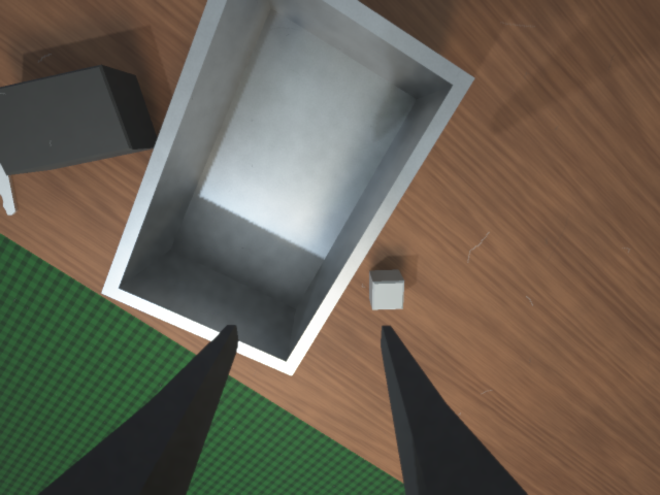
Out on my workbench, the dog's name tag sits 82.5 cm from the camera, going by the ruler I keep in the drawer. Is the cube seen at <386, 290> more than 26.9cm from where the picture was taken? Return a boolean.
false
